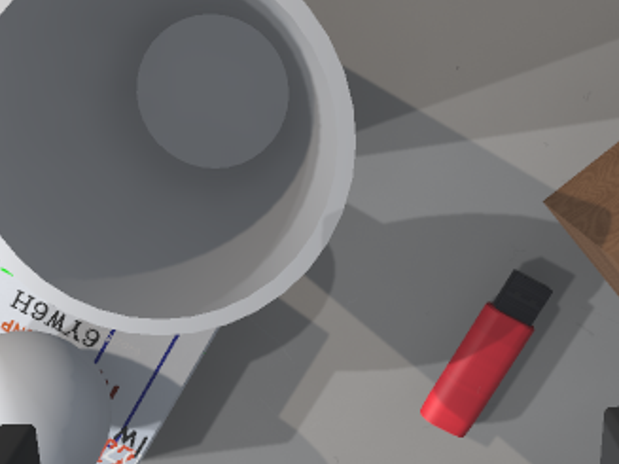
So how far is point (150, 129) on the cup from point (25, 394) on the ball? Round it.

0.08 m

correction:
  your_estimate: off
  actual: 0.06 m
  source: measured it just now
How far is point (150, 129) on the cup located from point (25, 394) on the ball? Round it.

0.06 m

